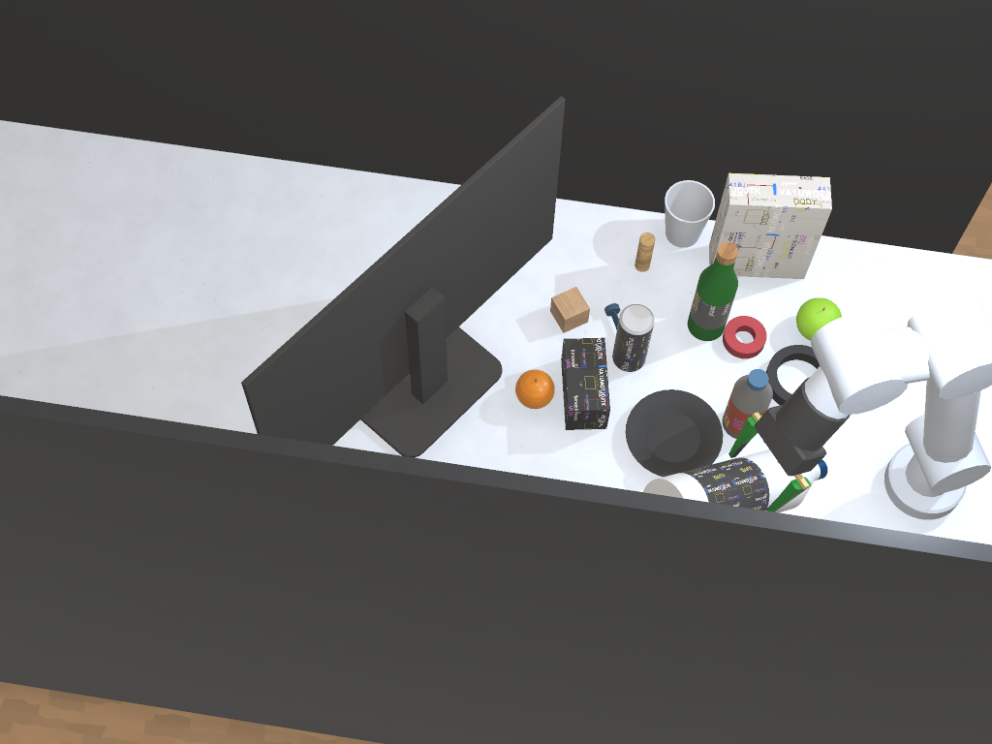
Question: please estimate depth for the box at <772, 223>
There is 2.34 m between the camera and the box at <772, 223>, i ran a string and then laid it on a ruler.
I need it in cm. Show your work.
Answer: Depth = 234.0 cm (from the question)
Answer: 234.0 cm
